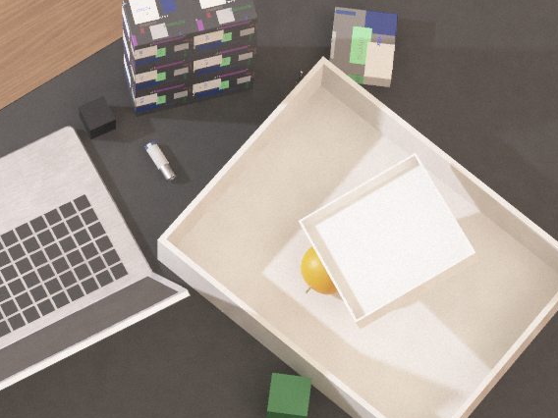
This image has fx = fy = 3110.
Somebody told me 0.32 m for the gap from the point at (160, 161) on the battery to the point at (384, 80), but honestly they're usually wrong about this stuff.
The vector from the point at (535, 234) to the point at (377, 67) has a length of 0.29 m.
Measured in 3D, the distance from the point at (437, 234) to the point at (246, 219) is 0.25 m.
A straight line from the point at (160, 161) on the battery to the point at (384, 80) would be 0.29 m long.
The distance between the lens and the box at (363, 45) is 3.74 m.
